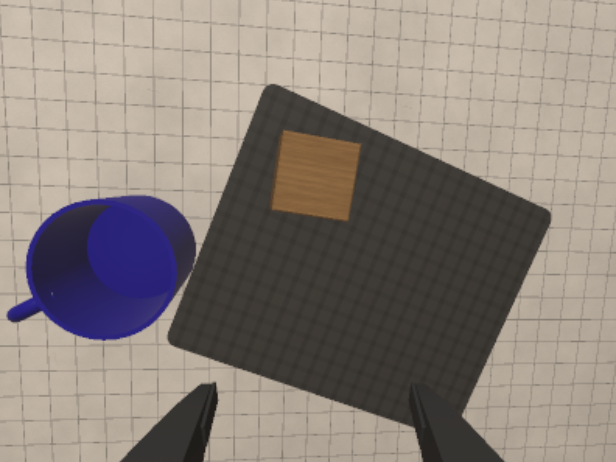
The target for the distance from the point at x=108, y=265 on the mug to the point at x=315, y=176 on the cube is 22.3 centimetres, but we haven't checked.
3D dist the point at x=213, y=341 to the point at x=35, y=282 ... 14.9 centimetres
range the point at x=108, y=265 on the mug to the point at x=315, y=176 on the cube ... 17.4 centimetres
